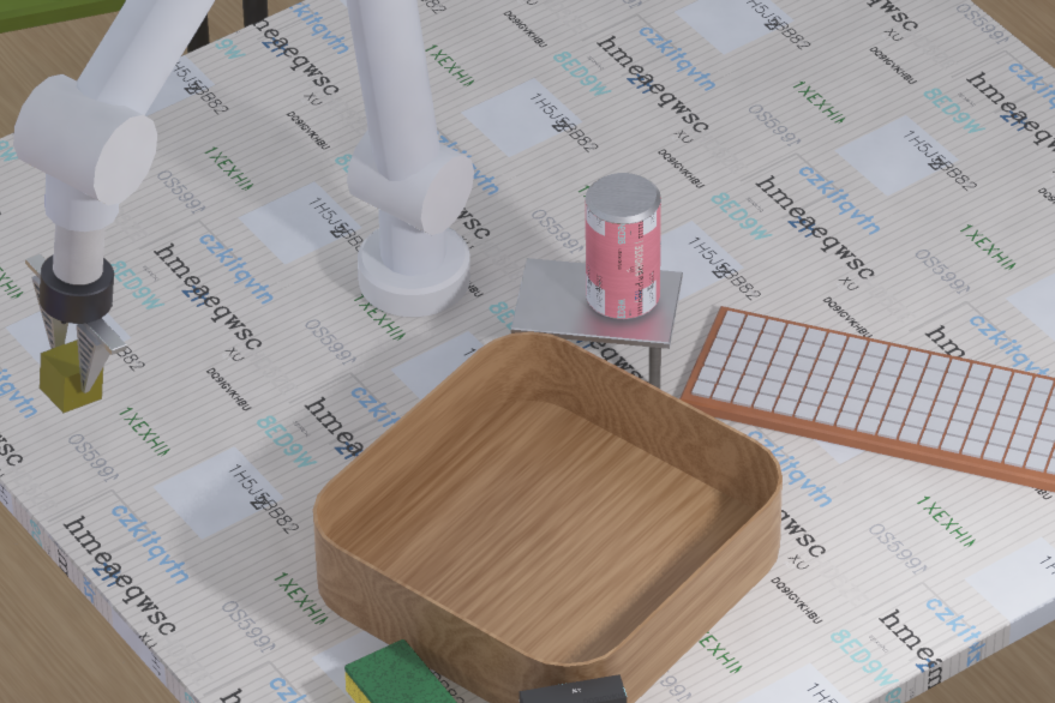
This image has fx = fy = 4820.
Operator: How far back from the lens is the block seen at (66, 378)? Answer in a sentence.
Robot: The block seen at (66, 378) is at a depth of 13 feet.
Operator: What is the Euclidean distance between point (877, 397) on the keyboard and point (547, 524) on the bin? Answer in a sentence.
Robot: Measured point to point, point (877, 397) on the keyboard and point (547, 524) on the bin are 1.1 feet apart.
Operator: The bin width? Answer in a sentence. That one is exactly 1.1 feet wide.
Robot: The bin measures 1.1 feet across.
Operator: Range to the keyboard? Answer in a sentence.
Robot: The keyboard sits 14.1 feet from the camera.
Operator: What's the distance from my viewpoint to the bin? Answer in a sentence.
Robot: The bin sits 13.8 feet from the camera.
